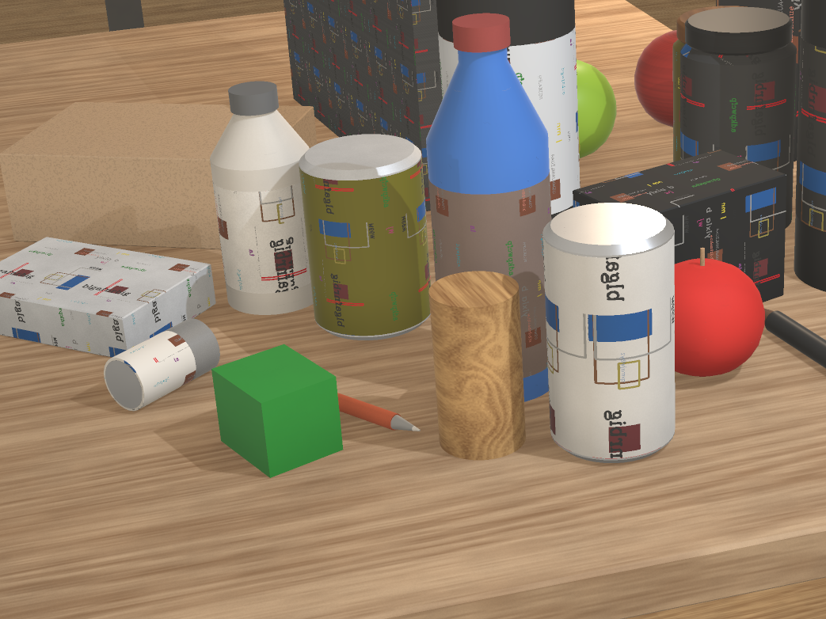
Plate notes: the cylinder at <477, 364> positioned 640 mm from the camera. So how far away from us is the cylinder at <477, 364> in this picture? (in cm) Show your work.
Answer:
Depth ≈ 64.0 cm (given)
There's nothing to calculate: the depth is 64.0 cm.
